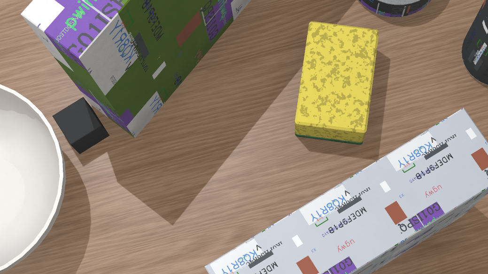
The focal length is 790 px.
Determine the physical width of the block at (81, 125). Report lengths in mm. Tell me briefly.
For the block at (81, 125), the width is 32 millimetres.
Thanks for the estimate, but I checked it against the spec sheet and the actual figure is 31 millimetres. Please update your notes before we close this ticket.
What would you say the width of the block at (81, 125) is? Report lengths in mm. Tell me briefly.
The width across the block at (81, 125) works out to 31 millimetres.
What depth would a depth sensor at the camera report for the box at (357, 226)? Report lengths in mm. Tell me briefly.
The box at (357, 226) is at a depth of 518 millimetres.
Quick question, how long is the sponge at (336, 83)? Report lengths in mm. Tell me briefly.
Along its longest axis, the sponge at (336, 83) measures 98 millimetres.
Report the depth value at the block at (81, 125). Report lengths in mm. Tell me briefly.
The distance between the lens and the block at (81, 125) is 664 millimetres.
